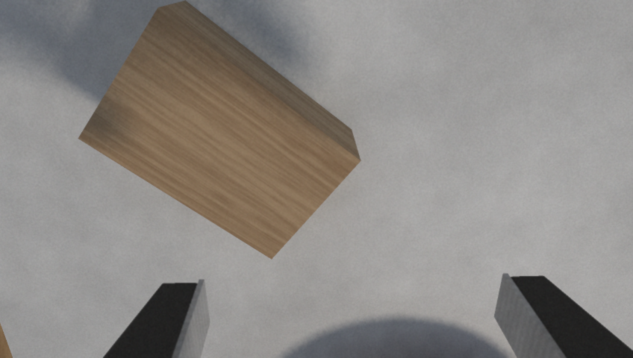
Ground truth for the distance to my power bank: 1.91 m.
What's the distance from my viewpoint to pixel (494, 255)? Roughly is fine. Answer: 0.2 m
